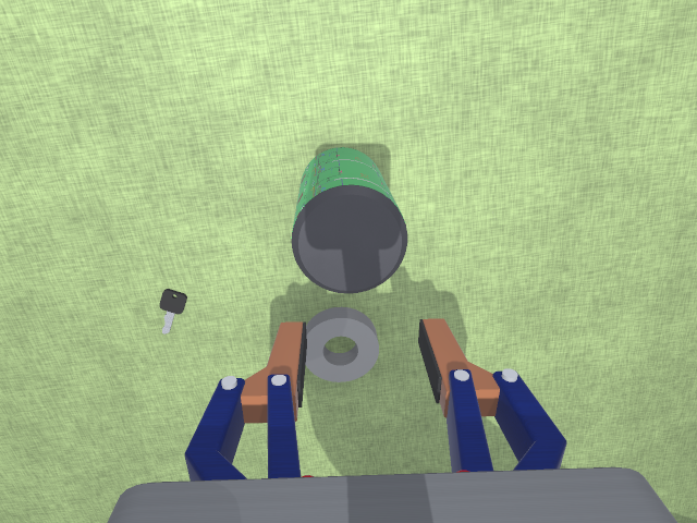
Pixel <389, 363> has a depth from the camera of 43 centimetres.
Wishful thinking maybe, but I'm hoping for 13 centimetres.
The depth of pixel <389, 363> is 43 centimetres.
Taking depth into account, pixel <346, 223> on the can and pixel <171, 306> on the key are 22 centimetres apart.
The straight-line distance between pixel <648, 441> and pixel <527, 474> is 53 centimetres.
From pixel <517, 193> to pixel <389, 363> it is 20 centimetres.
